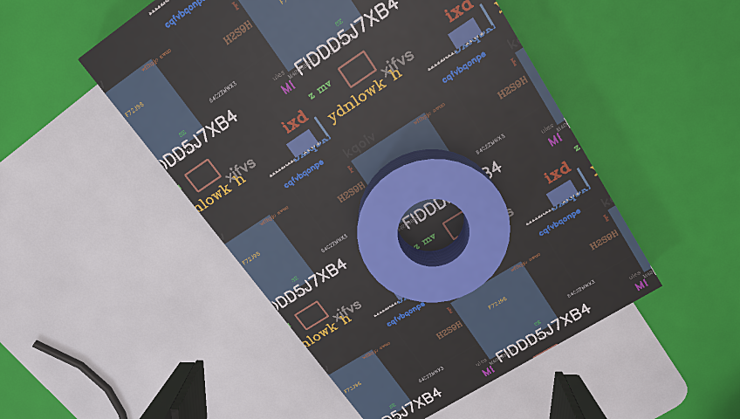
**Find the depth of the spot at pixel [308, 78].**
284 millimetres

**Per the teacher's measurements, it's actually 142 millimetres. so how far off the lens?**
142 millimetres

